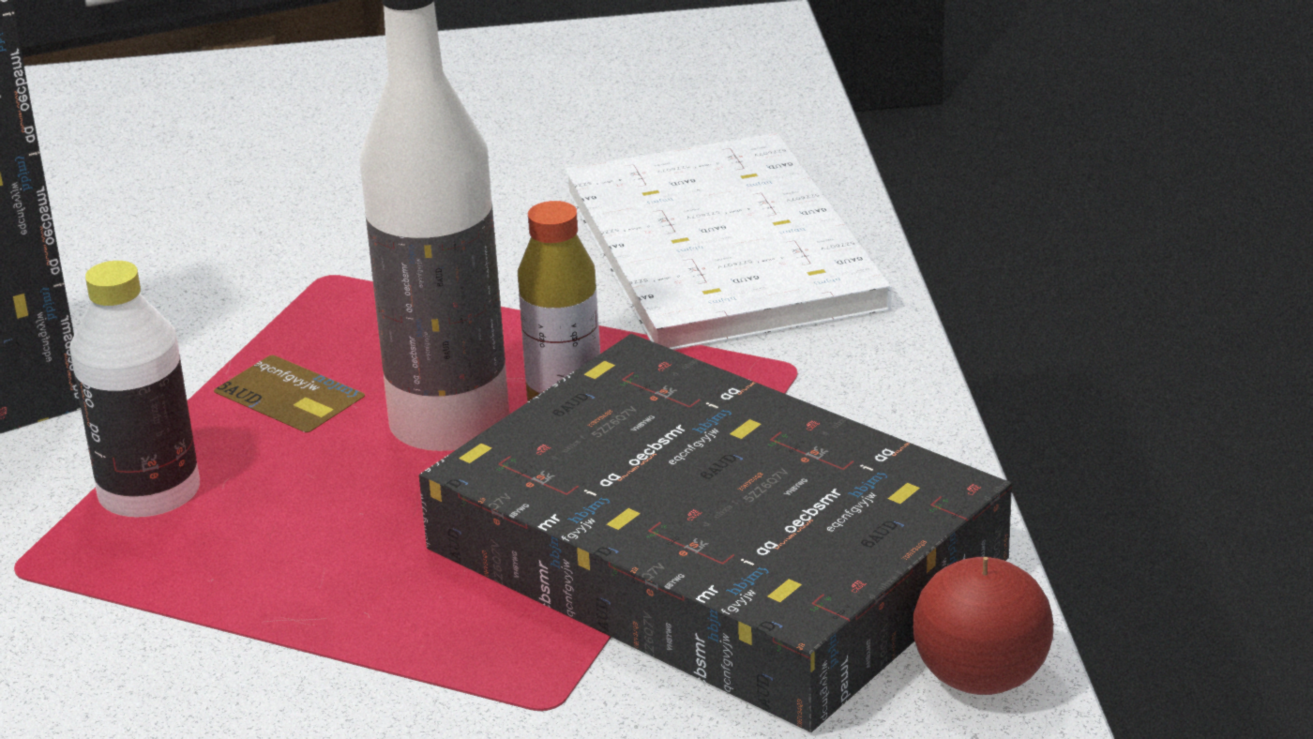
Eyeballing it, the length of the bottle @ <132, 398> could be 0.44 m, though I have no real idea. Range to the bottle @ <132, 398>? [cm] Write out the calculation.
Actual size: about 15.7 cm
Opposite edges: (109, 261), (153, 515)
Size in the image = sqrt((153 - 109)^2 + (515 - 261)^2) = 258 px
Focal length: about 2580 px
Depth = focal length * actual size / size in the image = 2580 * 15.7 / 258 = 157.0 cm
